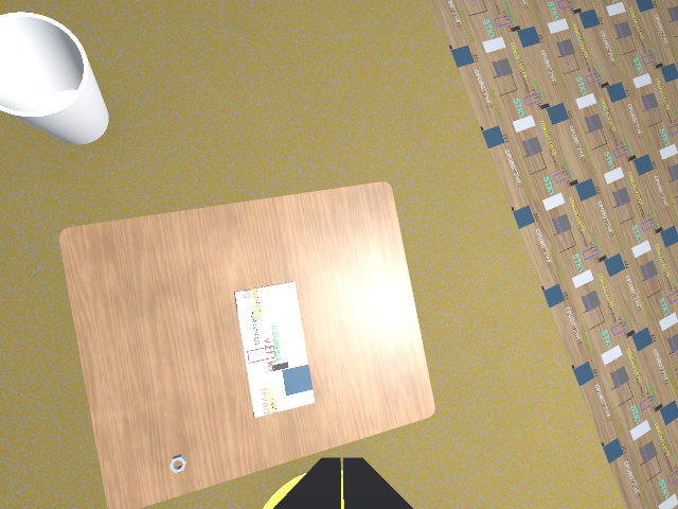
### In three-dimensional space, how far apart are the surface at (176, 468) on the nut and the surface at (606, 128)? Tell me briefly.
Close to 154.3 cm.

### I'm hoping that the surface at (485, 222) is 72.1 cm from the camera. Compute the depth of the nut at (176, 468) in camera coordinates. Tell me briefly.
I'd estimate 38.4 cm.

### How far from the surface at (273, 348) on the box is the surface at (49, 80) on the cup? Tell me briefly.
Roughly 31.2 cm in a straight line.

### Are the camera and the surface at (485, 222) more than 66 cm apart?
no

